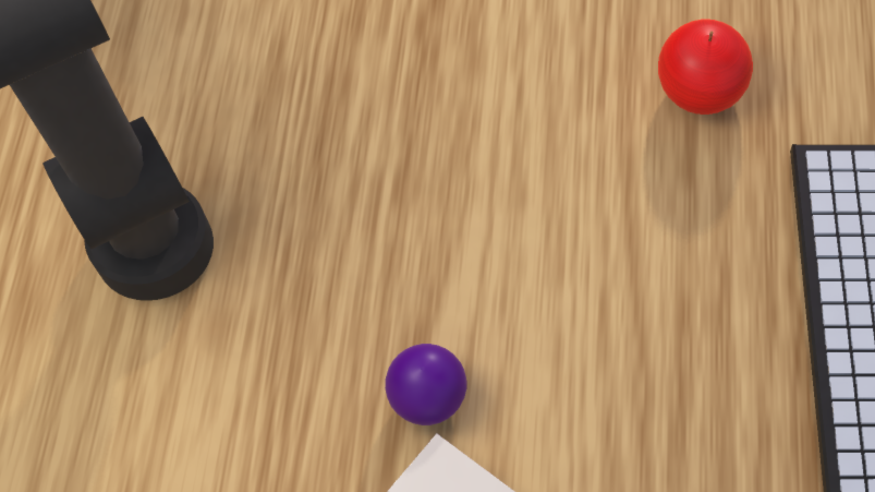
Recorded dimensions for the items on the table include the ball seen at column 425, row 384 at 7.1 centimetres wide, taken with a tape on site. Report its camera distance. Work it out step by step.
Real span = 7.1 cm (from the question)
Opposite edges: (385, 384), (465, 384)
Apparent span = 465 - 385 = 80 px
Focal length ≈ 1300 px
Depth = focal length · real span / apparent span = 1300 · 7.1 / 80 = 115.4 cm
